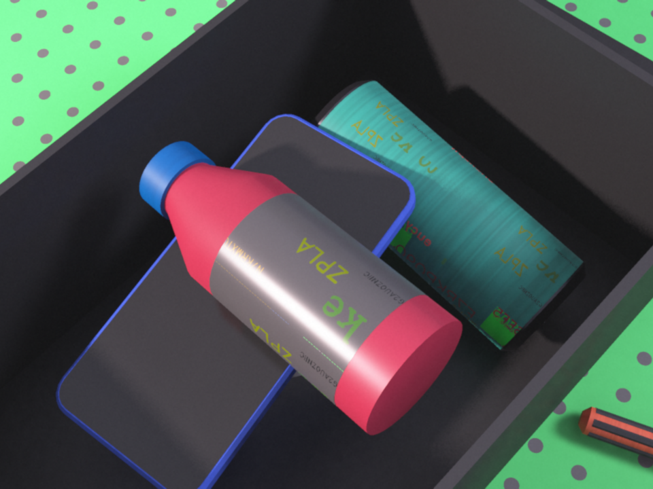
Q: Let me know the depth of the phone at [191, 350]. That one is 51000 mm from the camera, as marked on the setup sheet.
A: That 51000 mm doesn't fit this picture. I'd estimate 369 mm.
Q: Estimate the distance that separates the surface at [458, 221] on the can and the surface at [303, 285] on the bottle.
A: 101 mm
